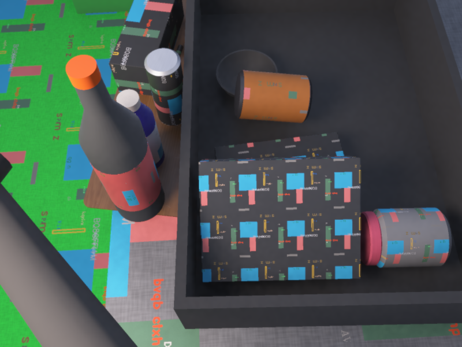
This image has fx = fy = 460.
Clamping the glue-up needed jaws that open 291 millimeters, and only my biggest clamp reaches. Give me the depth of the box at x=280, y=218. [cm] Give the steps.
Physical size ≈ 20.5 cm
Opposite edges: (200, 220), (360, 217)
Size in pixels = √((360 - 200)² + (220 - 217)²) = 160 px
Distance from the camera = focal length · physical size / size in pixels = 460 · 20.5 / 160 = 58.9 cm
